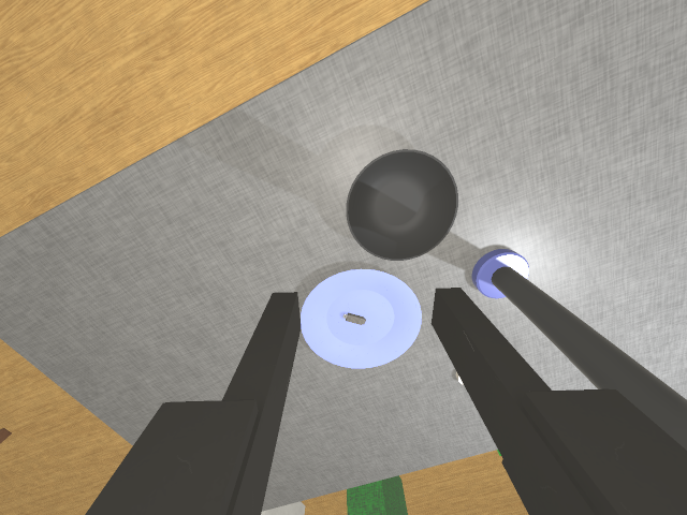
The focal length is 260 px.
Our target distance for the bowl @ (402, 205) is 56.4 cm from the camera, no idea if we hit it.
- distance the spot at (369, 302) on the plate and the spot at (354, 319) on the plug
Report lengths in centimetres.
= 4.3
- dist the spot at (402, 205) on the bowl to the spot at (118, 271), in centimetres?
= 50.4
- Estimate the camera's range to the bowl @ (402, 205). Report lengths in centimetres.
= 41.6
